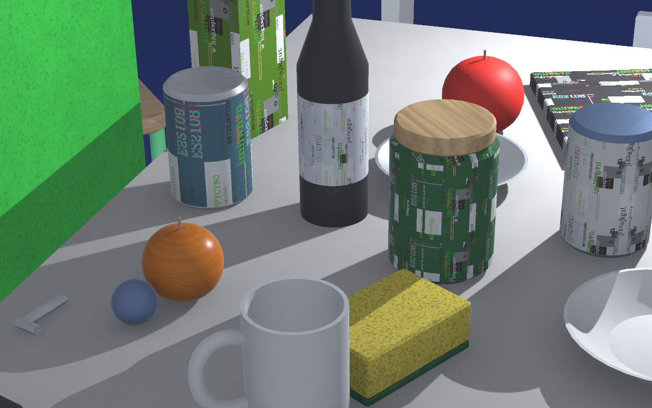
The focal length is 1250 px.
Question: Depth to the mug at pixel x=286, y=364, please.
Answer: roughly 77.2 cm

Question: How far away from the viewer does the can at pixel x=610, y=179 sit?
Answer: roughly 98.5 cm

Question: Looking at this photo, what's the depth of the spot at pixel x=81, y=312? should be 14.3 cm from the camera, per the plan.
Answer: roughly 96 cm

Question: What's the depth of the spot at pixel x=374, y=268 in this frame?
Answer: roughly 101.2 cm

